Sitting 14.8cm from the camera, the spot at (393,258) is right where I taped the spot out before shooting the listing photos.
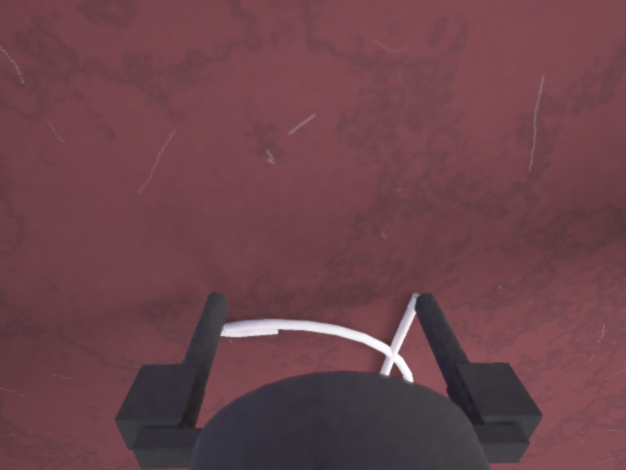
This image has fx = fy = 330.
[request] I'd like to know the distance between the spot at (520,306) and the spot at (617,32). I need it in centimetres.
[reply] I get 12.3cm.
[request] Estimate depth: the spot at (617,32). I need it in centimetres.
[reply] 10.5cm from the camera.
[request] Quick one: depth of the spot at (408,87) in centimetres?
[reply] The depth is 11cm.
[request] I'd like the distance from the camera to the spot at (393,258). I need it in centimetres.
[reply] The camera is 14.8cm from the spot at (393,258).
